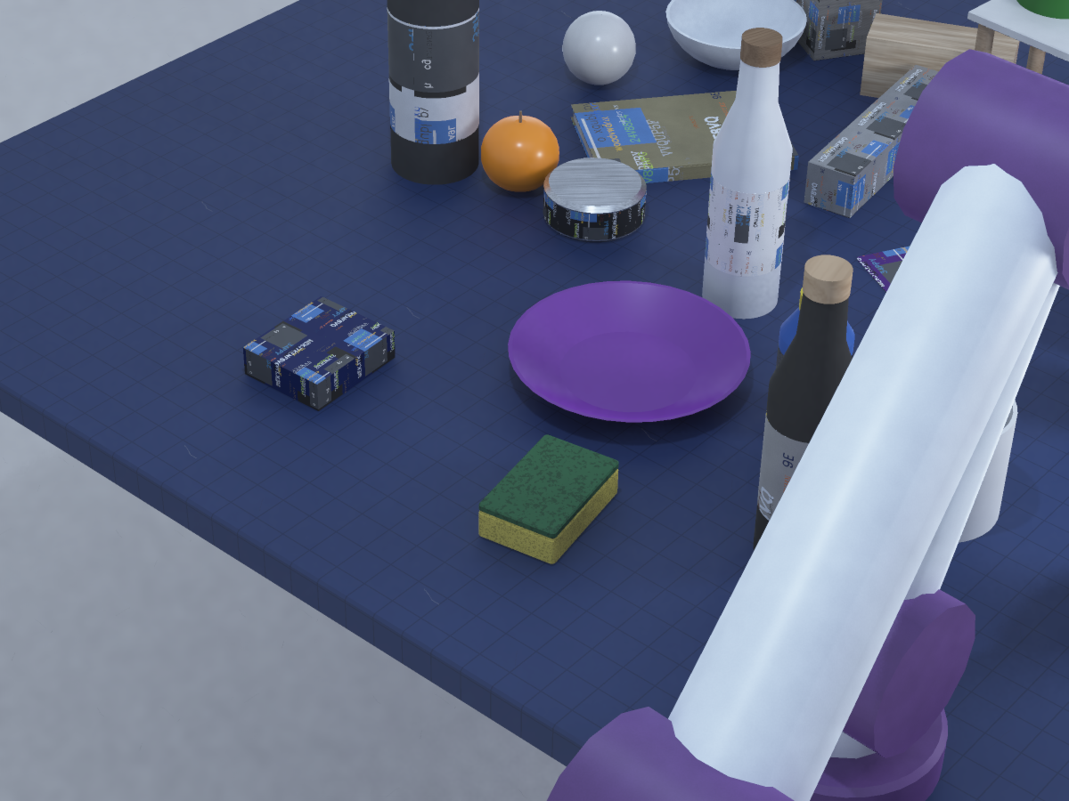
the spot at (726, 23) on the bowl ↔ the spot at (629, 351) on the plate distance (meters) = 0.54
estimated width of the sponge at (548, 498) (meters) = 0.07
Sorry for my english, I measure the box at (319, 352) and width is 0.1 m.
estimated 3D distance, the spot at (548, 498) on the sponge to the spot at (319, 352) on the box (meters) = 0.26
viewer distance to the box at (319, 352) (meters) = 1.81
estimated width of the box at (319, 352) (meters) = 0.1
